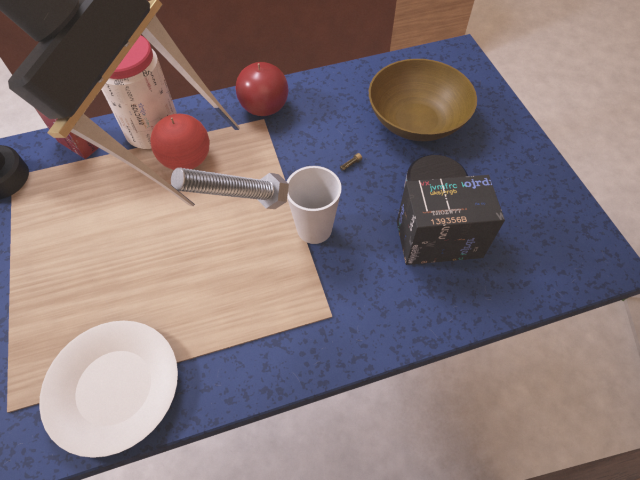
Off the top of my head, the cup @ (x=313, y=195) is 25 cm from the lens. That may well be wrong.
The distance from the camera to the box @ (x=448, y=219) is 56.3 cm.
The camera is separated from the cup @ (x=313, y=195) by 63.8 cm.
